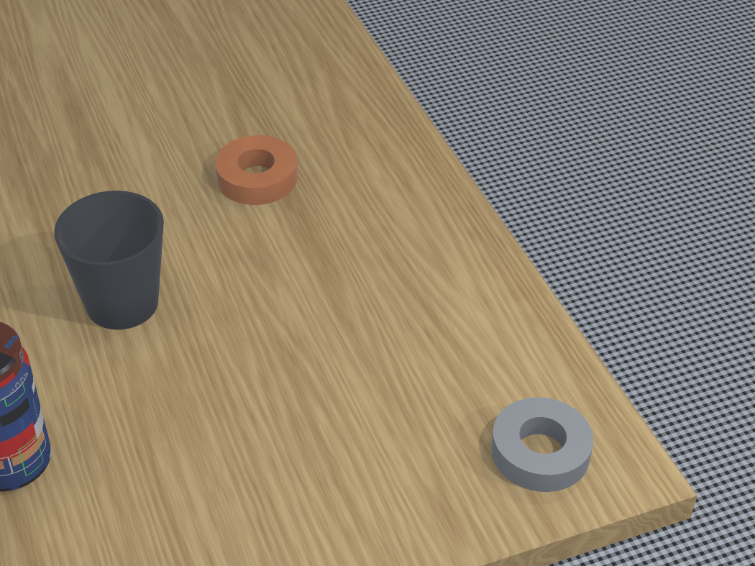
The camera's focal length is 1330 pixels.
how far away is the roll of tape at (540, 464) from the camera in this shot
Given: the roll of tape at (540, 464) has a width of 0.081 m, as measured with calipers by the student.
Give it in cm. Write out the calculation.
Real size ≈ 8.1 cm (as stated)
Edge pixels: (492, 435), (591, 453)
Size in the image = √((591 − 492)² + (453 − 435)²) = 101 px
Depth = focal length × real size / size in the image = 1330 × 8.1 / 101 = 106.7 cm
